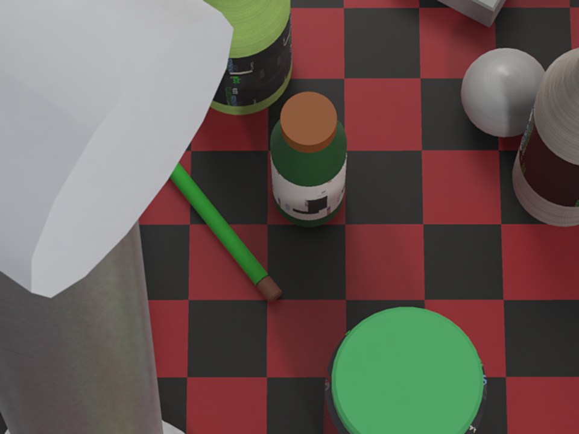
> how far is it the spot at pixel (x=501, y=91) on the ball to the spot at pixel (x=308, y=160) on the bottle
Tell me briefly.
Somewhere around 14 cm.
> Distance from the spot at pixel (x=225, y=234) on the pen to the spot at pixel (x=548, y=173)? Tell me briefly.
Looks like 20 cm.
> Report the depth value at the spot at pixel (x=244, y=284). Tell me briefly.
Around 113 cm.
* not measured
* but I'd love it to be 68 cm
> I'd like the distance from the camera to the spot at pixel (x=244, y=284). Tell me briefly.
The depth is 113 cm.
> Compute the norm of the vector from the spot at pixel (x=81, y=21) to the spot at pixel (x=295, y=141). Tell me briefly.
It comes to 57 cm.
